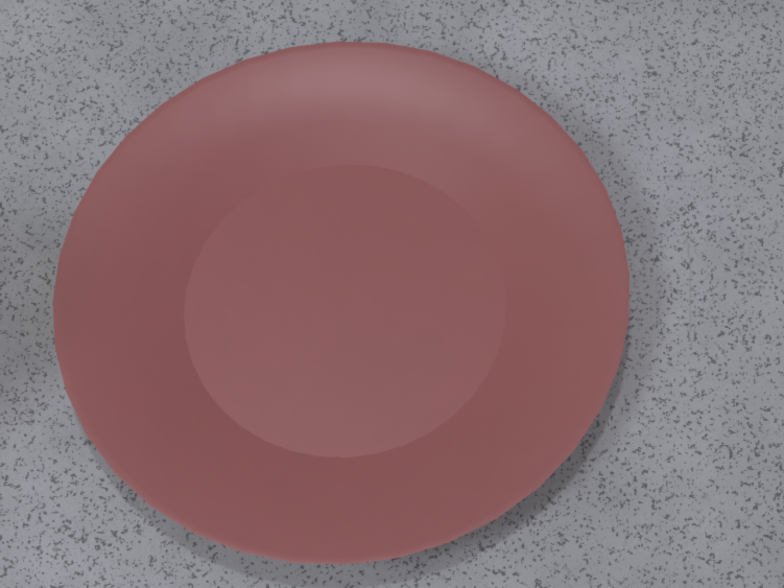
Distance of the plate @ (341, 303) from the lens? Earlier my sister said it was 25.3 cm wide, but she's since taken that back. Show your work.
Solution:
True size ≈ 19.4 cm
Edges: (53, 303), (628, 303)
Size in the image = 628 − 53 = 575 px
Focal length ≈ 2100 px
Depth = focal length × true size ÷ size in the image = 2100 × 19.4 ÷ 575 = 70.9 cm
